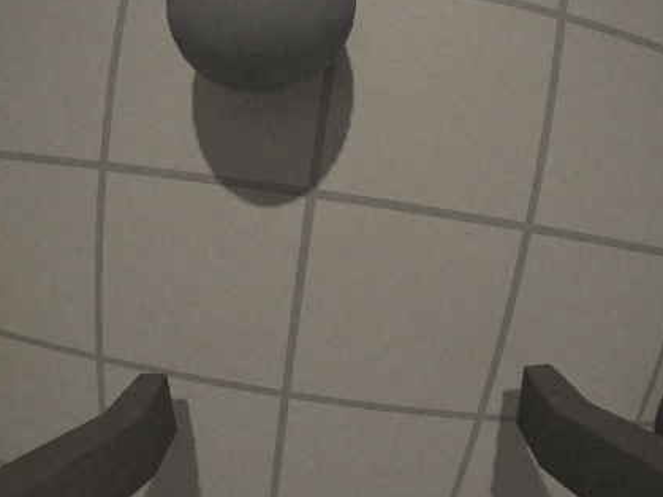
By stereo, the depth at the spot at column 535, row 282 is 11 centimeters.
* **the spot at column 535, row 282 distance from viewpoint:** 11 centimeters.
